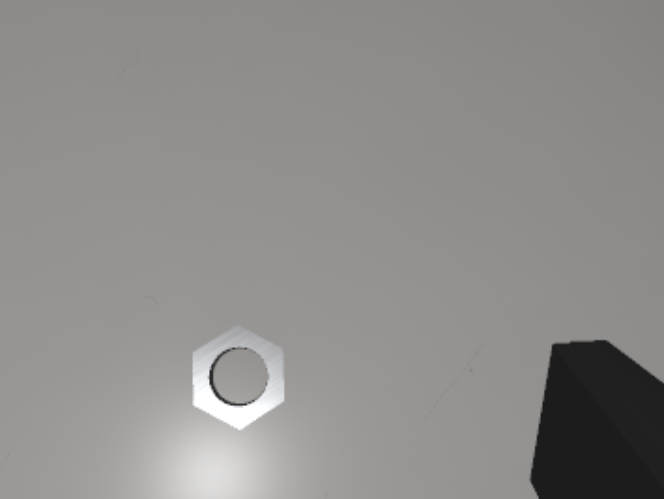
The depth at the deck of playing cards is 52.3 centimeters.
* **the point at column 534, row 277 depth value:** 19.2 centimeters
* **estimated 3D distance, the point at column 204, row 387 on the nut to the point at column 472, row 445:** 8.5 centimeters
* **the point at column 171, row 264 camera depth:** 17.9 centimeters
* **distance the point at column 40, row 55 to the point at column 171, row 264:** 8.1 centimeters
